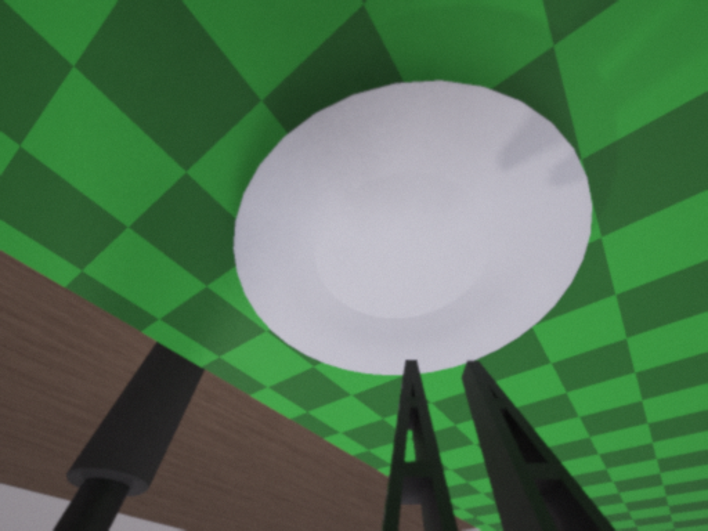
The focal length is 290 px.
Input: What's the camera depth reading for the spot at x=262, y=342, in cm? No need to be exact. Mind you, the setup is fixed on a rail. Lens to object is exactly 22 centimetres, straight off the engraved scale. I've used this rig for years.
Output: 22 centimetres
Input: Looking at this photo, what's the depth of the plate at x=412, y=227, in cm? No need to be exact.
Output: Approximately 16 centimetres
